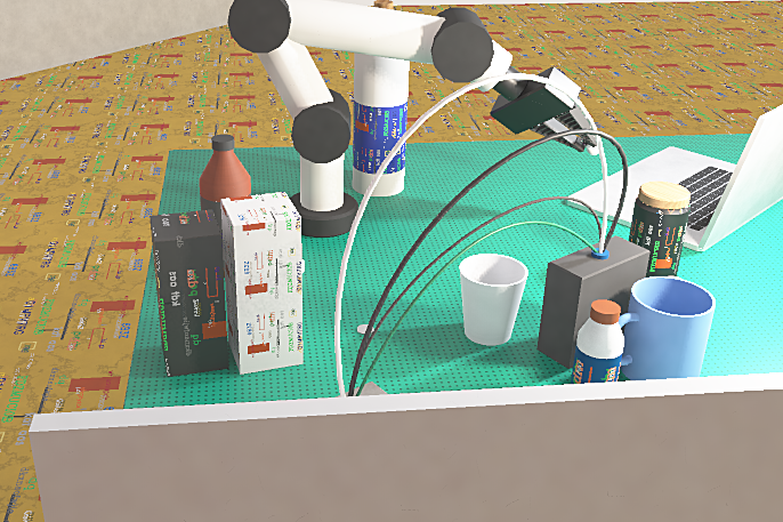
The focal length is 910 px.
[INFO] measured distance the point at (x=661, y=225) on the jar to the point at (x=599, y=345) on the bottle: 32 centimetres
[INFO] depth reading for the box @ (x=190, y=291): 100.6 centimetres
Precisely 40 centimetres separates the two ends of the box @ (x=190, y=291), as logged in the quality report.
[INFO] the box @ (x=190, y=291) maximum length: 40 centimetres
